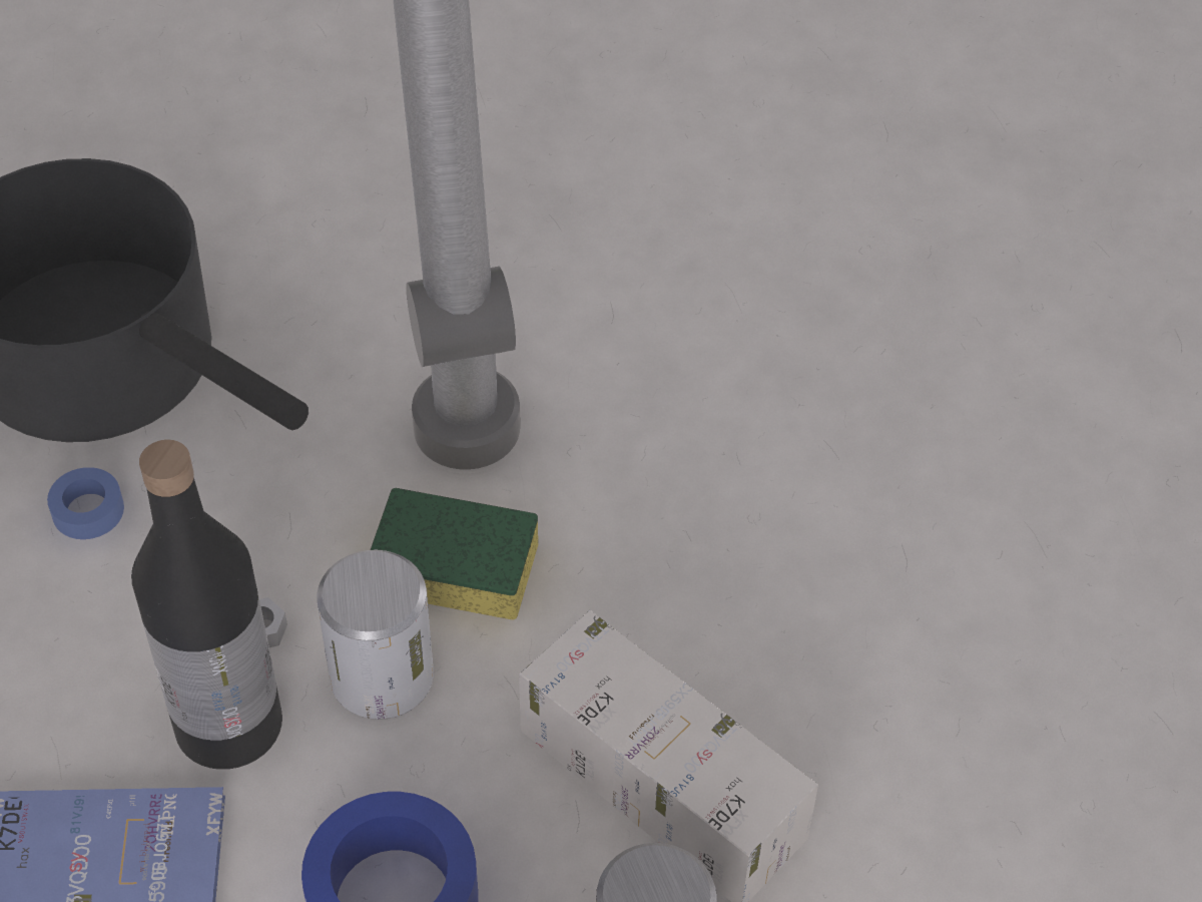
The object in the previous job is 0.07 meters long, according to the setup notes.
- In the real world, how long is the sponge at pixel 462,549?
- Approximately 0.12 meters.
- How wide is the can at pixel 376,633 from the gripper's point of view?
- Approximately 0.07 meters.
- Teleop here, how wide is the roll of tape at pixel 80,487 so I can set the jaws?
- About 0.05 meters across.
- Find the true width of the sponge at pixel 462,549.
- It measures about 0.08 meters.
